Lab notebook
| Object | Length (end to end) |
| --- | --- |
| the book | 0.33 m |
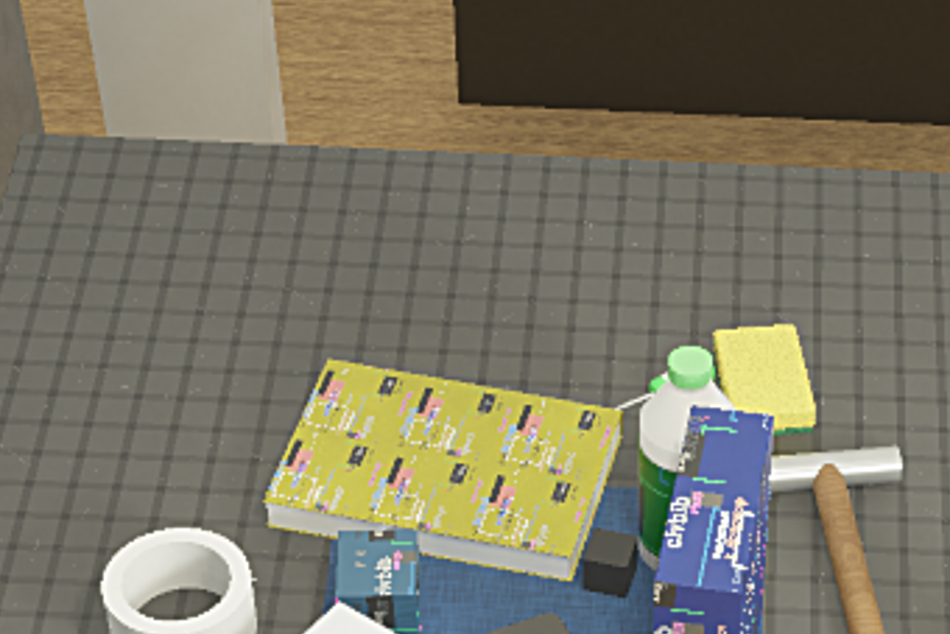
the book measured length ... 0.33 m.
